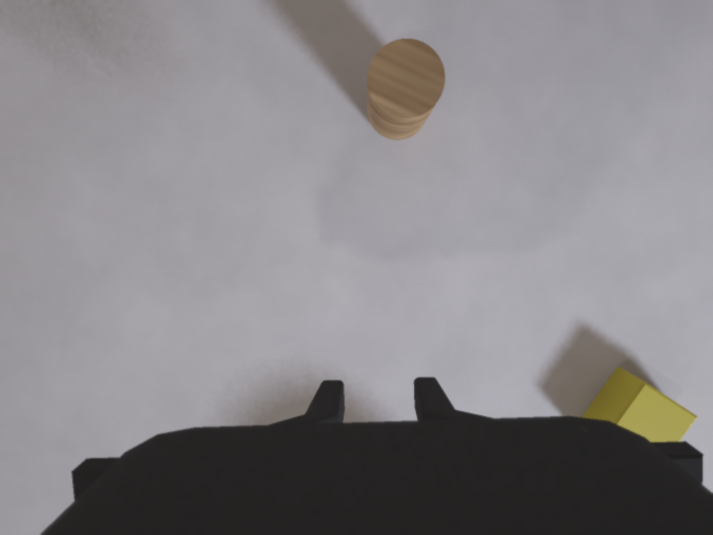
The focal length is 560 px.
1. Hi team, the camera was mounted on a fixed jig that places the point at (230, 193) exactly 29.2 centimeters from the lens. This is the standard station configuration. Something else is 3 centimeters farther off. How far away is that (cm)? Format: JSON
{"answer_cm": 32.2}
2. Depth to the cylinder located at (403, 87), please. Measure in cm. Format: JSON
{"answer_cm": 22.3}
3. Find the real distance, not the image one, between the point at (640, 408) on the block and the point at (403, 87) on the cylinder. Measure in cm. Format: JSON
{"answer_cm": 18.7}
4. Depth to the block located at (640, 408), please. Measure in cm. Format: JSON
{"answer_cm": 26.8}
